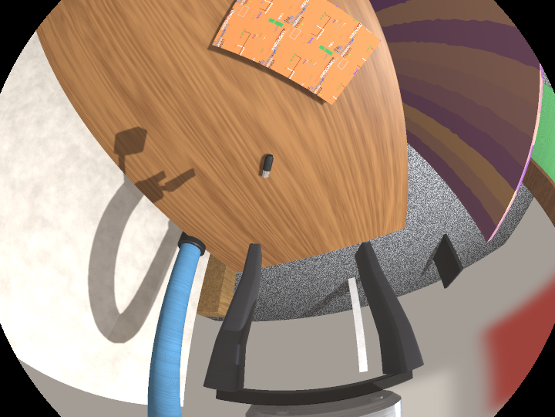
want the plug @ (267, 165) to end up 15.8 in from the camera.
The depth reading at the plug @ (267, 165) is 12.7 in.
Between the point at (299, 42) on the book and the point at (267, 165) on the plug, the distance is 8.3 in.
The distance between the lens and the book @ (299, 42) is 7 in.
